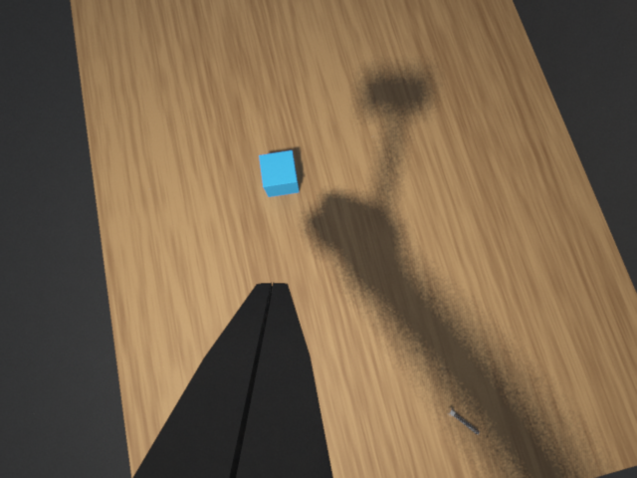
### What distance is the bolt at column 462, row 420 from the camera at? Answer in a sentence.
Along the camera's viewing axis, the bolt at column 462, row 420 is 13.4 inches out.

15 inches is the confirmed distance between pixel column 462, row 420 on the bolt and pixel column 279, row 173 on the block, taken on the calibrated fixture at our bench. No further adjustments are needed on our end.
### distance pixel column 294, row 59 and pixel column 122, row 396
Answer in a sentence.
The 3D distance between pixel column 294, row 59 and pixel column 122, row 396 comes to 20.7 inches.

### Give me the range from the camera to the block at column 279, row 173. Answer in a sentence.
The depth at the block at column 279, row 173 is 15.2 inches.

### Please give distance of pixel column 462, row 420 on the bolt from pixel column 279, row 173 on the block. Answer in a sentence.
In the real scene, pixel column 462, row 420 on the bolt and pixel column 279, row 173 on the block are separated by 15 inches, point to point.

